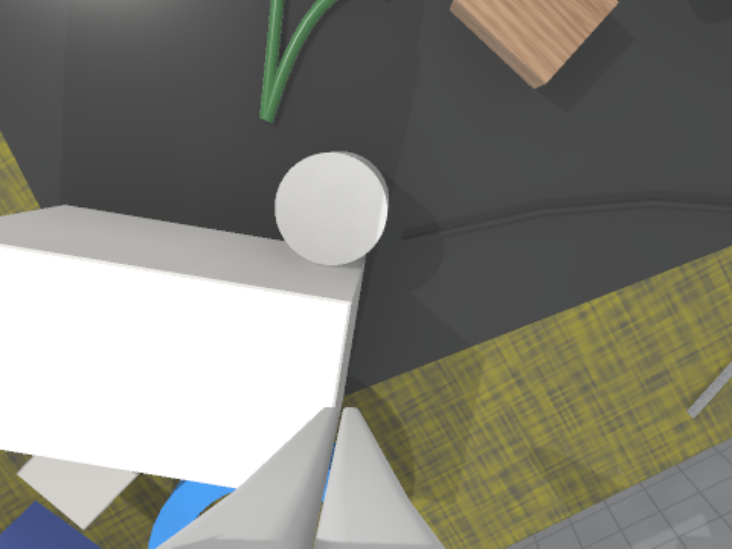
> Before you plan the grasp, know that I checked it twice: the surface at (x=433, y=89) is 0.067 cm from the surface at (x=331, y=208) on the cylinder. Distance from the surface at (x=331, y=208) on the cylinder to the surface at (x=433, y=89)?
I think there's been a mix-up: it looks like 0.067 meters, not 0.067 cm.
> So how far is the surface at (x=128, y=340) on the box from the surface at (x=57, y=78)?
Approximately 0.128 meters.
